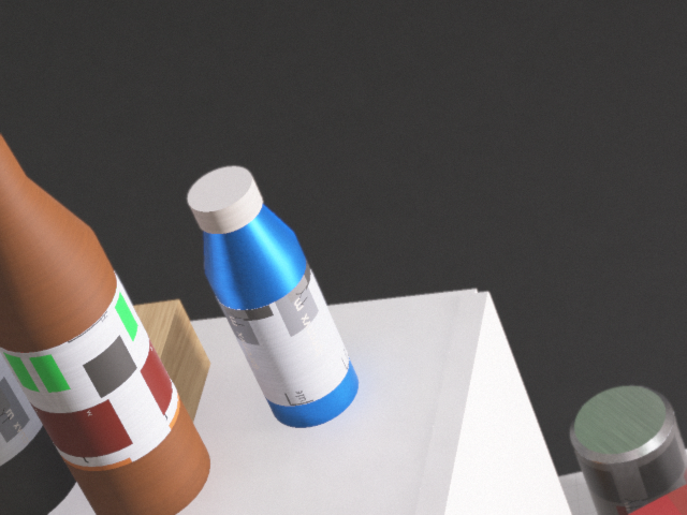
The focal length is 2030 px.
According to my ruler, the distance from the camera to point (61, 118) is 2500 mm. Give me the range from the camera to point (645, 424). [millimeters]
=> 932 mm.
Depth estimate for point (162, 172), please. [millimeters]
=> 2340 mm.
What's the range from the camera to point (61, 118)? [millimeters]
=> 2500 mm.
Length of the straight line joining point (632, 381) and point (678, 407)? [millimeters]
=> 59 mm.
